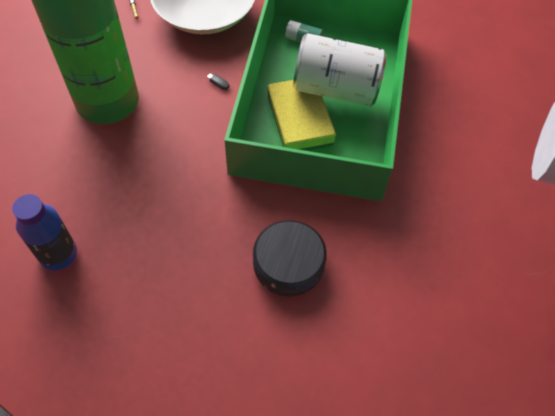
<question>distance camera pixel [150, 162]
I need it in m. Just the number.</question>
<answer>0.8</answer>
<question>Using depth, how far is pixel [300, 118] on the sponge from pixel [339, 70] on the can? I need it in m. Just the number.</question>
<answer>0.08</answer>
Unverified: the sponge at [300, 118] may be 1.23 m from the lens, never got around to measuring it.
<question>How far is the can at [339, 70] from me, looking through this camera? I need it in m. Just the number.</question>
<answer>0.77</answer>
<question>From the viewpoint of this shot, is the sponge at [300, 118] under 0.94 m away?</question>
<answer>yes</answer>
